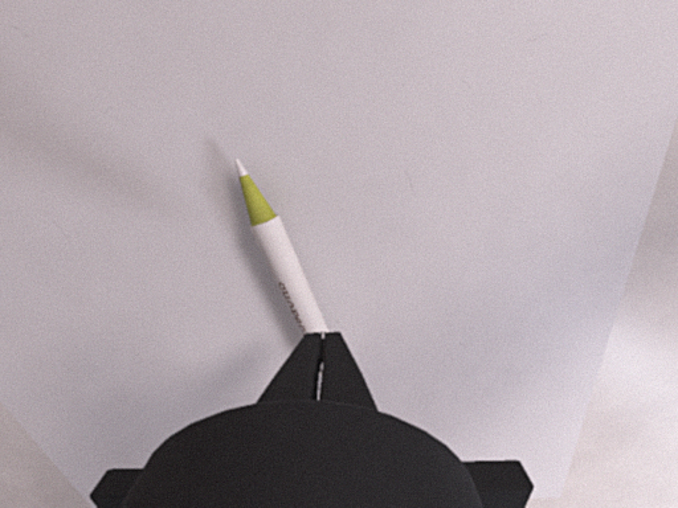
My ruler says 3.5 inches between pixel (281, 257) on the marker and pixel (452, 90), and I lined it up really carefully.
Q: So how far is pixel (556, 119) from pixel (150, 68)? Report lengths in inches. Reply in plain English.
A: I get 5.9 inches.
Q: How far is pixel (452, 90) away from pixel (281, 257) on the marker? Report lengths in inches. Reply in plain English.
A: It comes to 3.5 inches.
